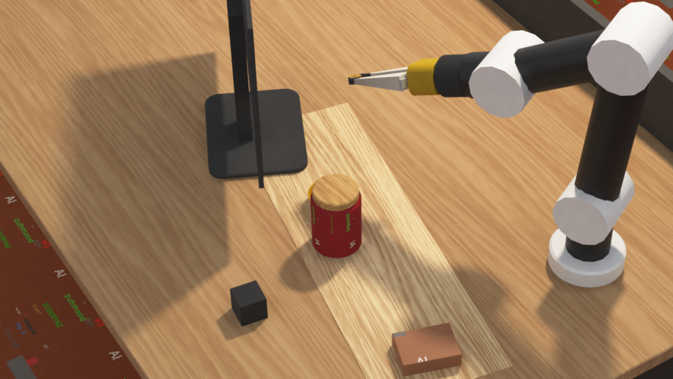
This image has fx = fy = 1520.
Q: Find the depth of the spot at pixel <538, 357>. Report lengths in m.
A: 2.28 m
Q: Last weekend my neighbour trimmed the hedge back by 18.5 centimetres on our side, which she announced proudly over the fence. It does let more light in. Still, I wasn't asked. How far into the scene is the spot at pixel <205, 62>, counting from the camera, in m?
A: 2.81 m
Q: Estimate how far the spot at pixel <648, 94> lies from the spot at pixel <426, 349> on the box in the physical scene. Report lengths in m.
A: 0.66 m
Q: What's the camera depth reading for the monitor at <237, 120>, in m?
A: 2.6 m
